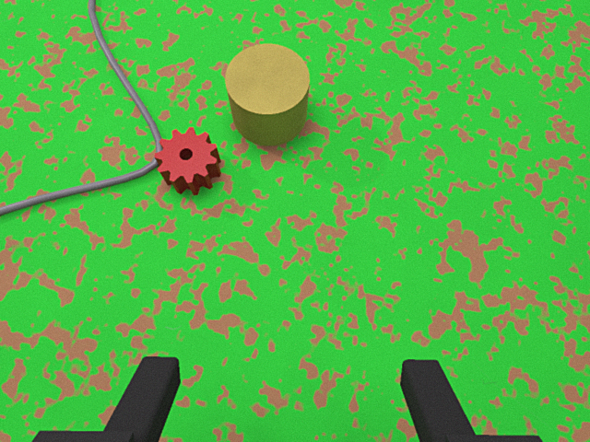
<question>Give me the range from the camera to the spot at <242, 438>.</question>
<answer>23.4cm</answer>
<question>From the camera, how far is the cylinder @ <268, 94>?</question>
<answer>26cm</answer>
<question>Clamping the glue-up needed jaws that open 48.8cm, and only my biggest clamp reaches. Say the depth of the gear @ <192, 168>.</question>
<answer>26.4cm</answer>
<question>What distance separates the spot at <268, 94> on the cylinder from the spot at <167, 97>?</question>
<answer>8.4cm</answer>
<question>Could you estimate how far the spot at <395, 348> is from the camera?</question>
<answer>25.1cm</answer>
